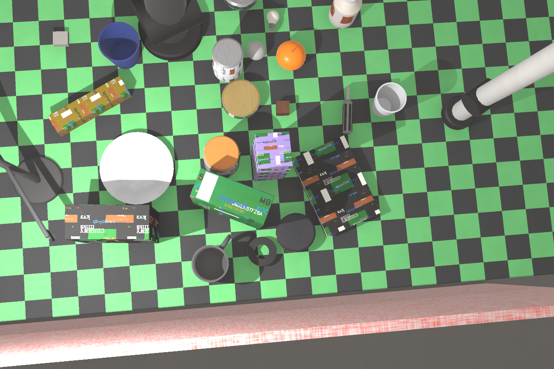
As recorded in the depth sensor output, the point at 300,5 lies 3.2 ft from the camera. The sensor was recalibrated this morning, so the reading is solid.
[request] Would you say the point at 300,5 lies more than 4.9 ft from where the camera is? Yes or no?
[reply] No.
